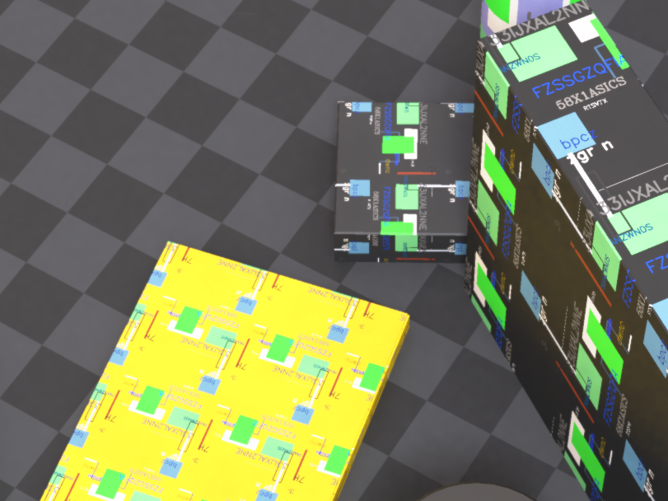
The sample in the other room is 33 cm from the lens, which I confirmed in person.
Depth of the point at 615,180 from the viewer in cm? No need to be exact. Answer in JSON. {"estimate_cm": 100}
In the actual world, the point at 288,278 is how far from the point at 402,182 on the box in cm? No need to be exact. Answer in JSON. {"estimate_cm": 8}
